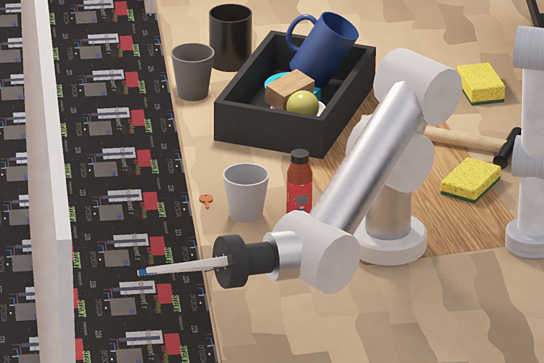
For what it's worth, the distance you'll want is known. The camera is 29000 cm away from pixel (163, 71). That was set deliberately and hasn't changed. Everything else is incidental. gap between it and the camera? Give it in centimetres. It looks closer to 657 cm, so I'd double-check that 29000 cm.
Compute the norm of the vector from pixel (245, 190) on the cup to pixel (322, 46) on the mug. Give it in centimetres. 45 cm
